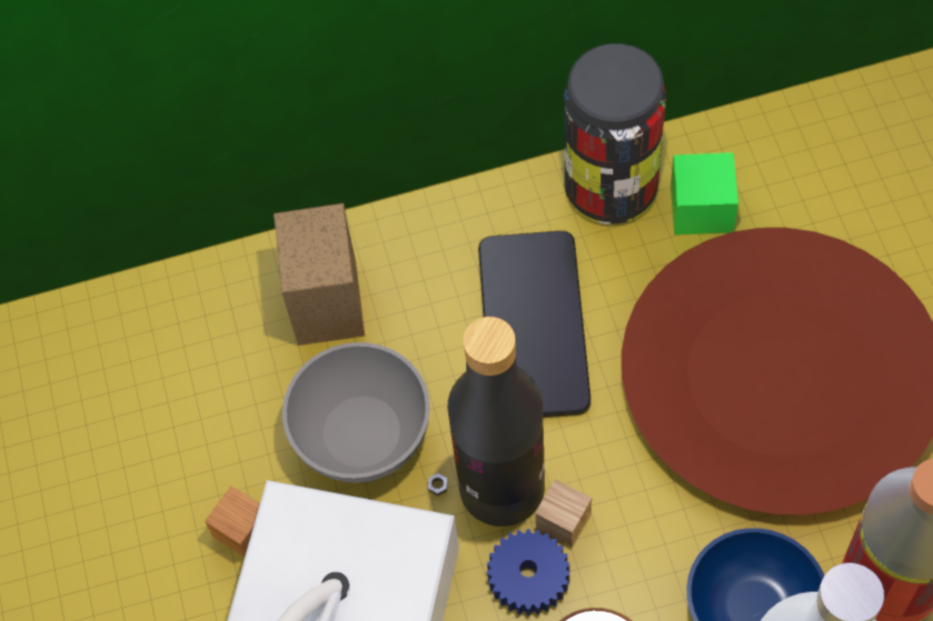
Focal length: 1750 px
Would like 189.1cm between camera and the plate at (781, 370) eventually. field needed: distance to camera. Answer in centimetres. 123.5
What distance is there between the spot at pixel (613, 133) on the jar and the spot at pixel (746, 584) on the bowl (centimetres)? 31.8
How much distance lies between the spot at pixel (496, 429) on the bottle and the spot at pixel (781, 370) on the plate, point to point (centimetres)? 27
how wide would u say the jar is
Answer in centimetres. 6.8
